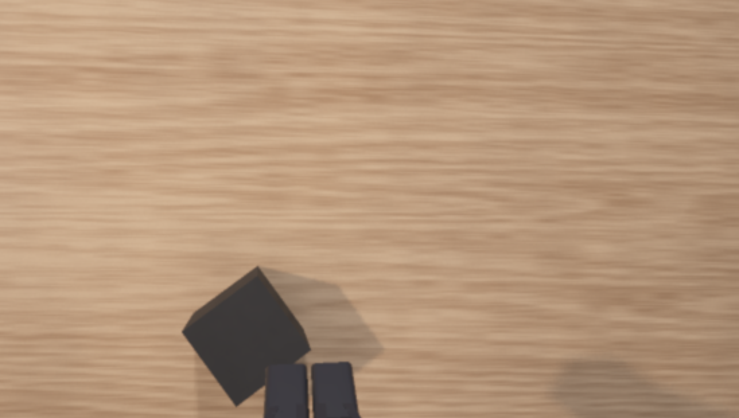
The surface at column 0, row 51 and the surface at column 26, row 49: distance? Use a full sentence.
The Euclidean distance from the surface at column 0, row 51 to the surface at column 26, row 49 measures 0.01 m.
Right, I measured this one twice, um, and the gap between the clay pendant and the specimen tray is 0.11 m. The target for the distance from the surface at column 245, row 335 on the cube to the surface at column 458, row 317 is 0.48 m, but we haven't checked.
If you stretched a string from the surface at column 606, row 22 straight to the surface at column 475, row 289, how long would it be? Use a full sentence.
Going straight from the surface at column 606, row 22 to the surface at column 475, row 289 covers 0.13 m.
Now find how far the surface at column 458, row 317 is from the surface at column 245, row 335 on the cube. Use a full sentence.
The segment joining the surface at column 245, row 335 on the cube and the surface at column 458, row 317 has a length of 0.09 m.
